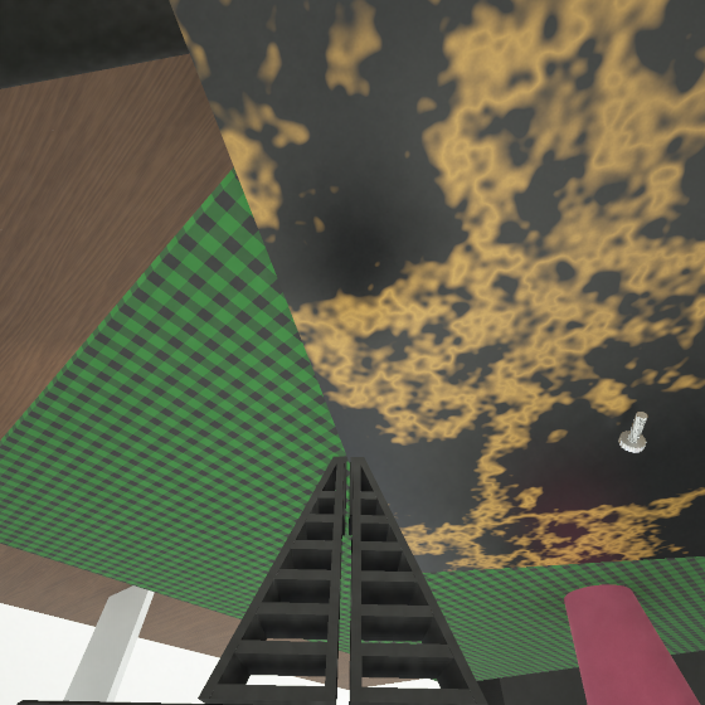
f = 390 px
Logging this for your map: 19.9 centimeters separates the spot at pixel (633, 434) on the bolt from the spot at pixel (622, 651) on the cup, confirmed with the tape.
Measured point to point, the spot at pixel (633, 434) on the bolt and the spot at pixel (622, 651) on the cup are 19.9 centimeters apart.
